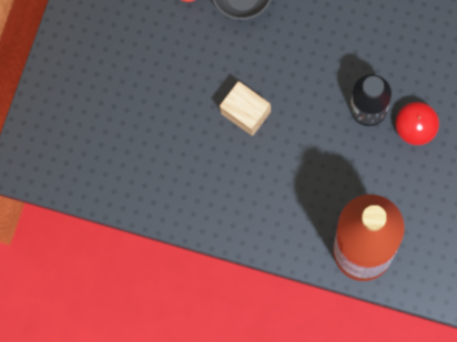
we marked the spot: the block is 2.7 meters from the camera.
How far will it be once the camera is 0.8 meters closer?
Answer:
1.9 meters
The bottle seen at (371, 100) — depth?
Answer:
2.62 meters
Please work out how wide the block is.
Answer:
0.08 meters
